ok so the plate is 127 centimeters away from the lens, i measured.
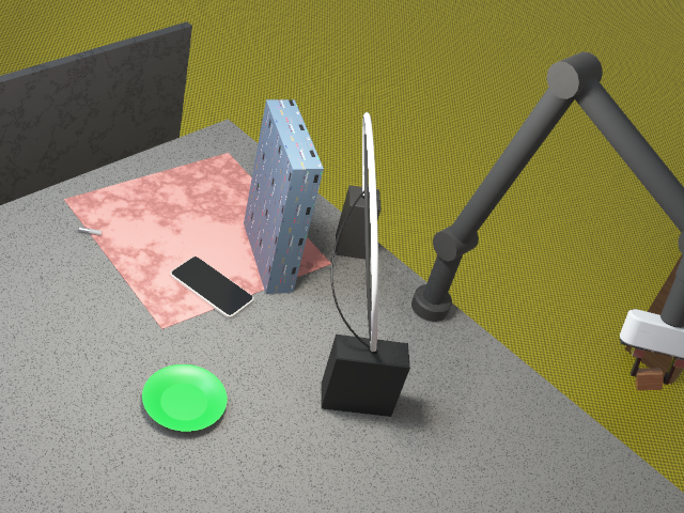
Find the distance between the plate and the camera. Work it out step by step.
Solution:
Depth = 127.0 cm (as stated)
There's nothing to calculate: the depth is 127.0 cm.
